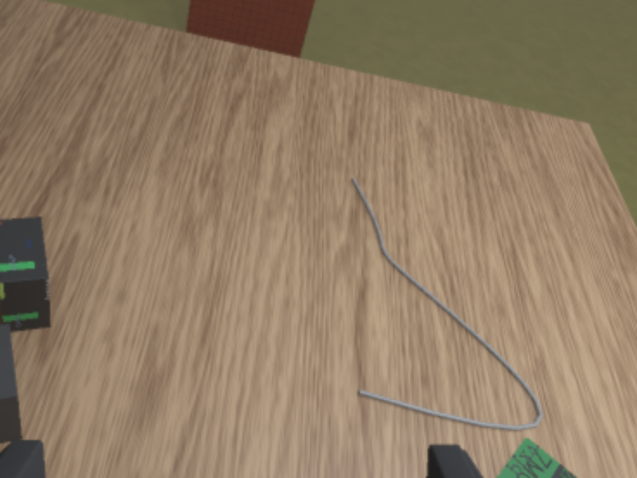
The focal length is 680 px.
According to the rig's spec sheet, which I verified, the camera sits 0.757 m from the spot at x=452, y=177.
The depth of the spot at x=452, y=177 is 0.757 m.
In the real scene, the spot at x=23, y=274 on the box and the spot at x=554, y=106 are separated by 2.509 m, point to point.
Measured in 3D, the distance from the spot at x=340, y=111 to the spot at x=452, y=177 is 0.151 m.
